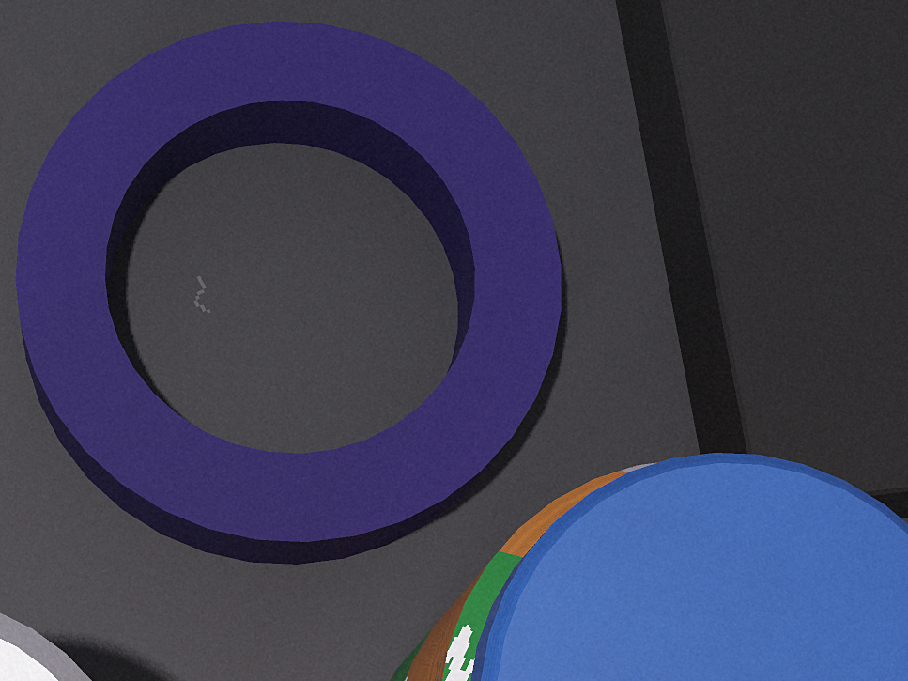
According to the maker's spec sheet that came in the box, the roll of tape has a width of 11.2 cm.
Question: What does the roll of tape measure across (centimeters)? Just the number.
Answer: 11.2

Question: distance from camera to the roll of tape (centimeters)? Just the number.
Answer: 45.6

